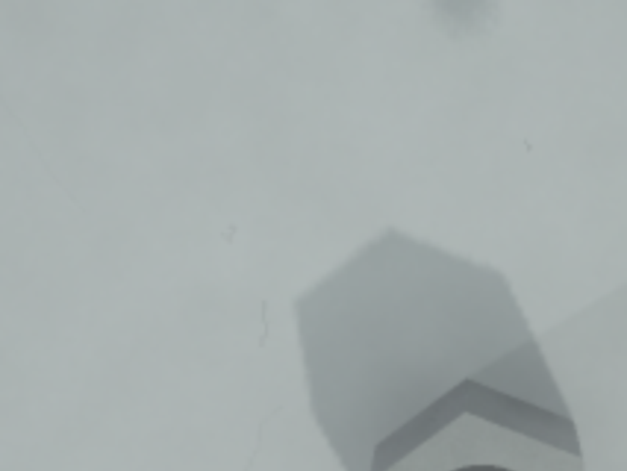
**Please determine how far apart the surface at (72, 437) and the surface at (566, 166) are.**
roughly 11 centimeters

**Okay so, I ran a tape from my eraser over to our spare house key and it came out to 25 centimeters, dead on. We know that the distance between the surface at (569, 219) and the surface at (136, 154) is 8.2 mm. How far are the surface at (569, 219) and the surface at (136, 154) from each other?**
That 8.2 mm doesn't fit this picture. I'd estimate 8.2 centimeters.

